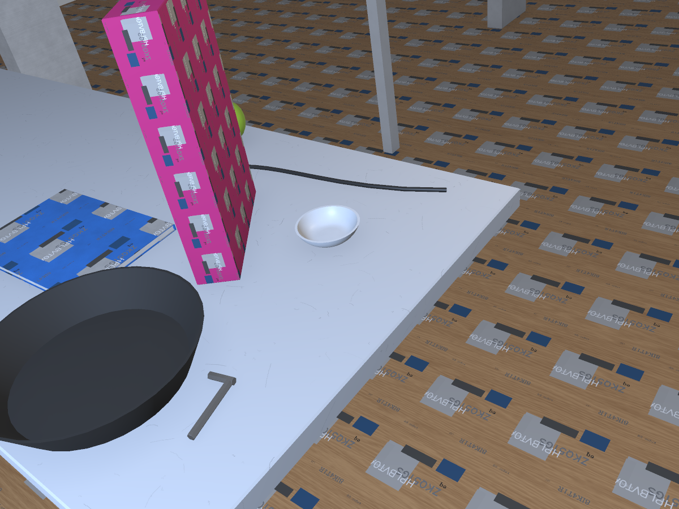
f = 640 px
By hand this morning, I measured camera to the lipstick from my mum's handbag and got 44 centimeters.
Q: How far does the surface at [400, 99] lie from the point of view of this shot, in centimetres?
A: 273.5
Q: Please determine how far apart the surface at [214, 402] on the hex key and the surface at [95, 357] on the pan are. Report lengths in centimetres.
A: 16.4
